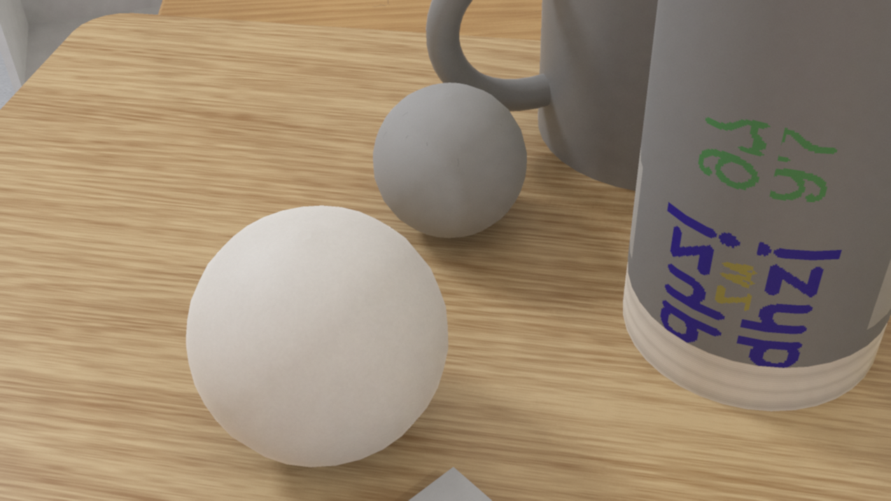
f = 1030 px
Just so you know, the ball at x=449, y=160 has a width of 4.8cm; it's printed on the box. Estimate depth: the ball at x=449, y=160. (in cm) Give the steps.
True size = 4.8 cm (as stated)
Endpoints: (373, 160), (526, 160)
Size in pixels = 526 − 373 = 153 px
Depth = focal length × true size ÷ size in pixels = 1030 × 4.8 ÷ 153 = 32.3 cm
